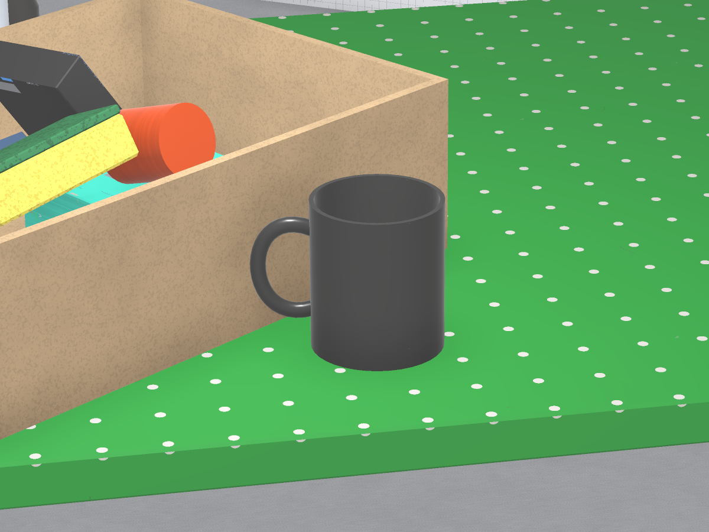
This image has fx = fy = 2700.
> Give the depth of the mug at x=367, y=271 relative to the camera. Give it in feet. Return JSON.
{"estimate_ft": 5.3}
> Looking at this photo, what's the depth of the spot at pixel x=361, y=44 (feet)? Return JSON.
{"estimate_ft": 7.2}
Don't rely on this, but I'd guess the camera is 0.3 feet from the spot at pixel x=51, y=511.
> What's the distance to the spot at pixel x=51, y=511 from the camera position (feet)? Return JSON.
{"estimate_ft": 11.3}
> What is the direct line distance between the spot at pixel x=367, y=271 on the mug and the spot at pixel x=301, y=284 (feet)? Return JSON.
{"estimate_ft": 0.4}
